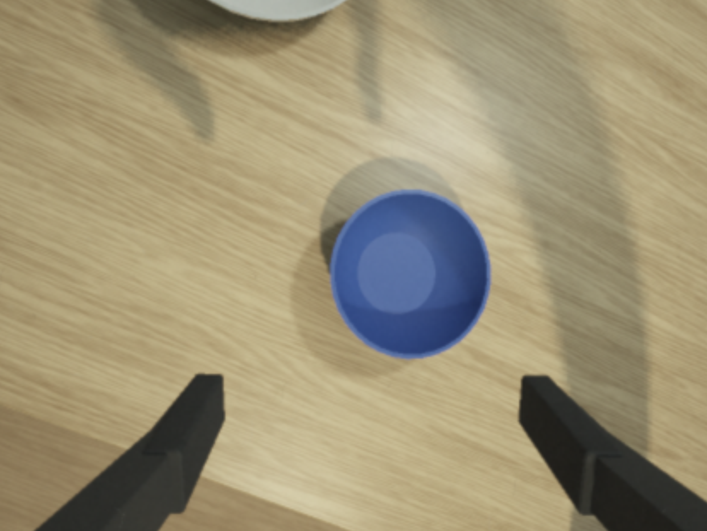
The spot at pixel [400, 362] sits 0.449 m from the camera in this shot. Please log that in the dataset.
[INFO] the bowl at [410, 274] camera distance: 0.447 m
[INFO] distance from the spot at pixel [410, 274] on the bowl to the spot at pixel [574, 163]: 0.217 m
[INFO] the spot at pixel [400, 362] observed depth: 0.449 m
